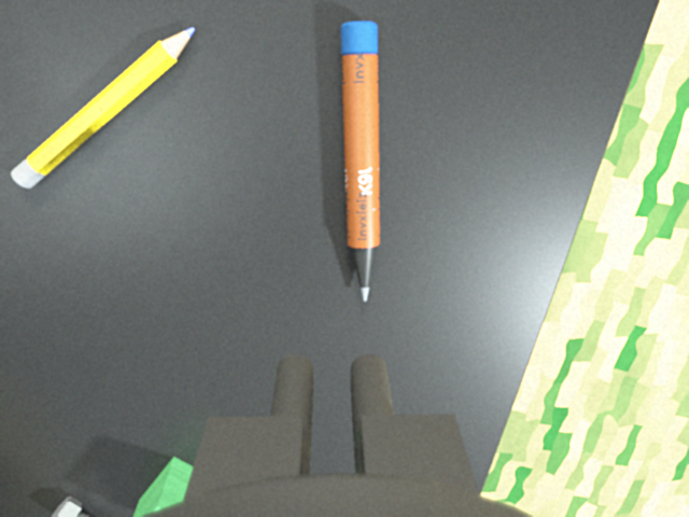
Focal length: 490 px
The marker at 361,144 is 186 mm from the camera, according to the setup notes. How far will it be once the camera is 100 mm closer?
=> 86 mm
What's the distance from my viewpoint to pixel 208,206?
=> 201 mm
